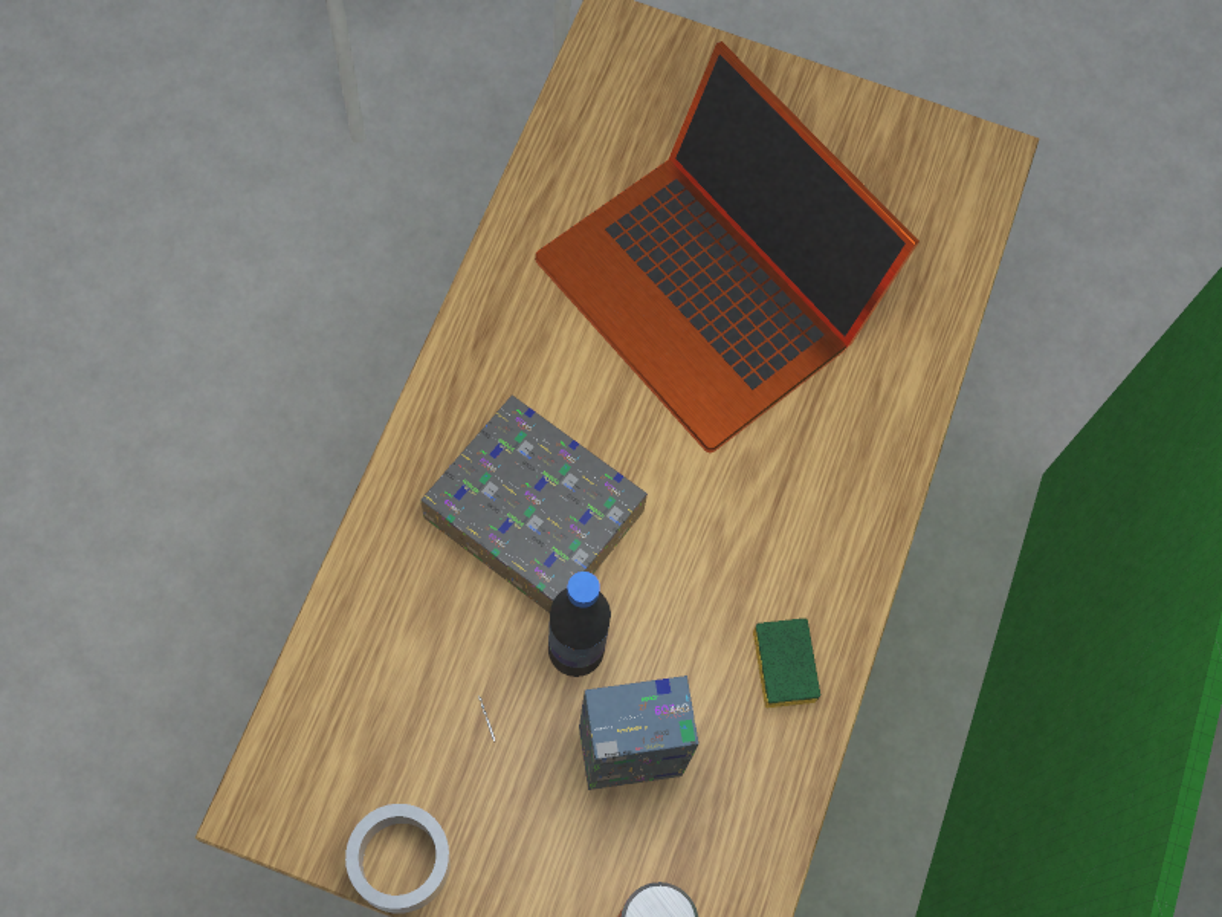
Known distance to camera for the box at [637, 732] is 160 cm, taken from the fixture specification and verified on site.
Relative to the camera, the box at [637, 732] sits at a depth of 160 cm.
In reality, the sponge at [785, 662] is 6 cm wide.
